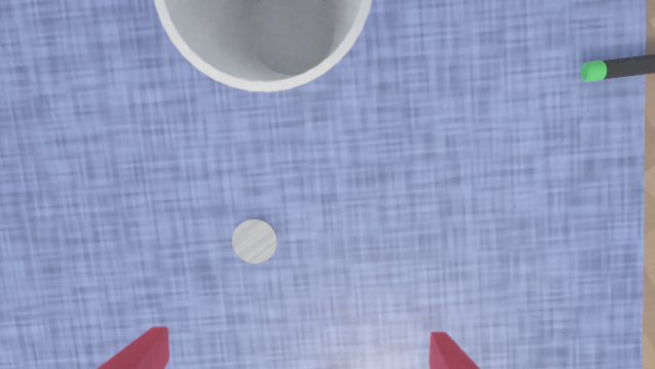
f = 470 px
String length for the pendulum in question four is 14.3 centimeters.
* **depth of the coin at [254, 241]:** 24.8 centimeters.
